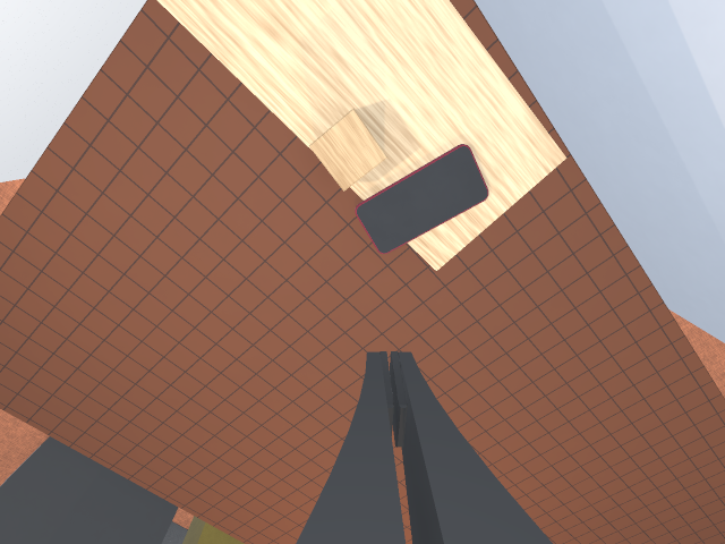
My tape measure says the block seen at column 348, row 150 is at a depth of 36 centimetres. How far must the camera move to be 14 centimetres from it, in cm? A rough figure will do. 22 centimetres.
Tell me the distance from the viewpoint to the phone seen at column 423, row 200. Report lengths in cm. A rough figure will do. 43 centimetres.
